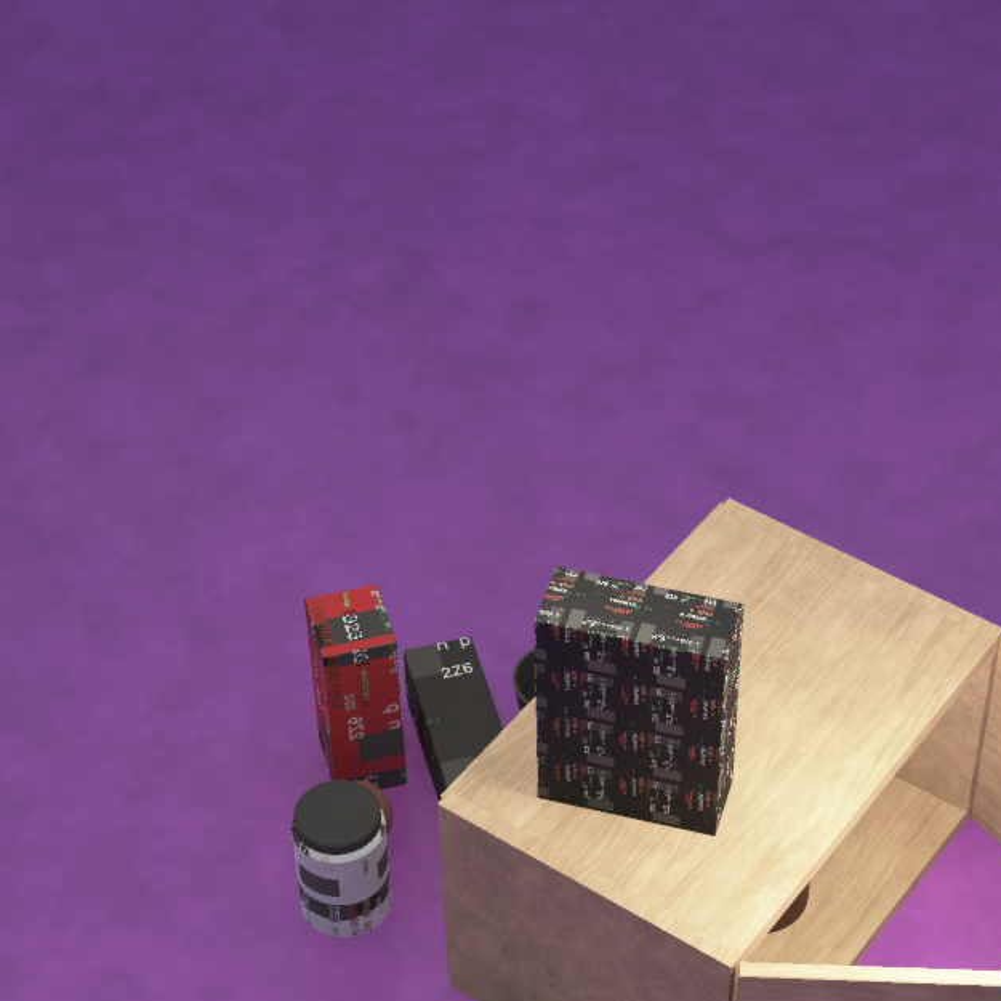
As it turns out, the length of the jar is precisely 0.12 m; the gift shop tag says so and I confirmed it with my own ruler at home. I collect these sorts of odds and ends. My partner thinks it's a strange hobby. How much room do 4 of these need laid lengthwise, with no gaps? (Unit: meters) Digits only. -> 0.48
